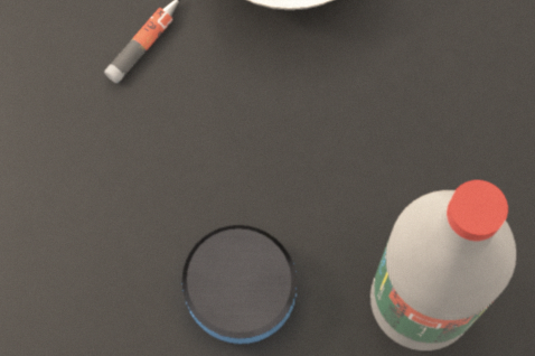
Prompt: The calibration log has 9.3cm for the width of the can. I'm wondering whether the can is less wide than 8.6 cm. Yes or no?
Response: no

